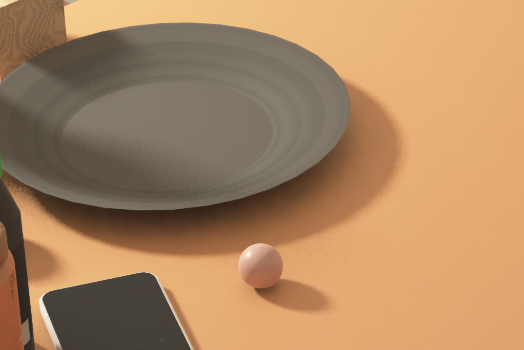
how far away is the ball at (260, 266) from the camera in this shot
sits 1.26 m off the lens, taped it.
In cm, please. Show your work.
Depth = 126.0 cm (from the question)
No estimate is needed, so the answer is 126.0 cm.
